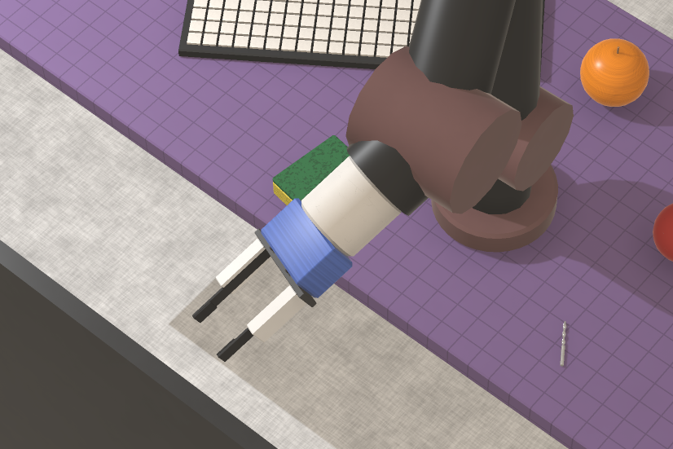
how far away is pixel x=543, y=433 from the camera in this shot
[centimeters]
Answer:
308 cm
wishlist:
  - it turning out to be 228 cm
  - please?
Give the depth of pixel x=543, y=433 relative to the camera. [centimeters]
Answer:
308 cm
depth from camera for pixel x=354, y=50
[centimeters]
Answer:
250 cm
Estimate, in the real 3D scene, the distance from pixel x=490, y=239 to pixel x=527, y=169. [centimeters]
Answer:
13 cm
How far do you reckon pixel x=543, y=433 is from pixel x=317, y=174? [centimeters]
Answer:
85 cm
